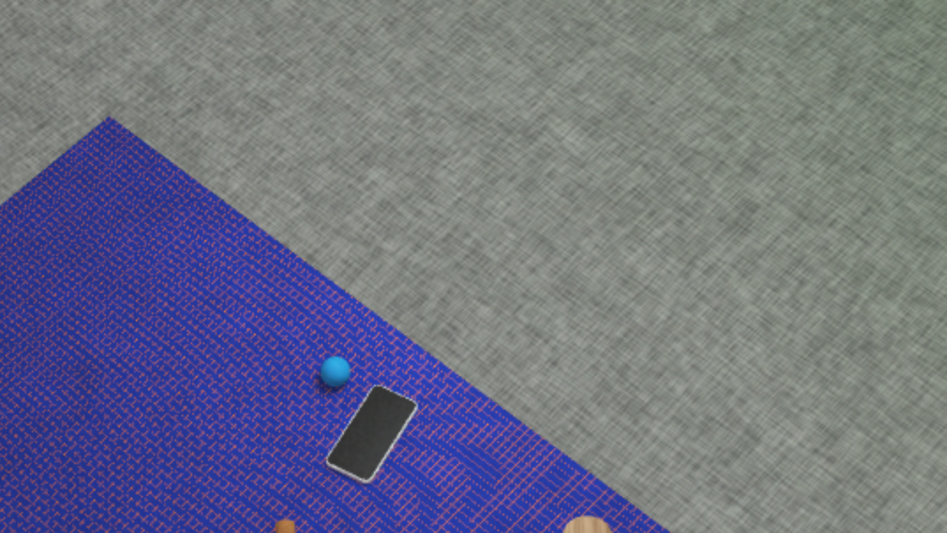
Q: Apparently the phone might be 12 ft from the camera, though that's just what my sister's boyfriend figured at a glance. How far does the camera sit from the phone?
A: 10.6 ft.
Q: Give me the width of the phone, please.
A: 0.2 ft.
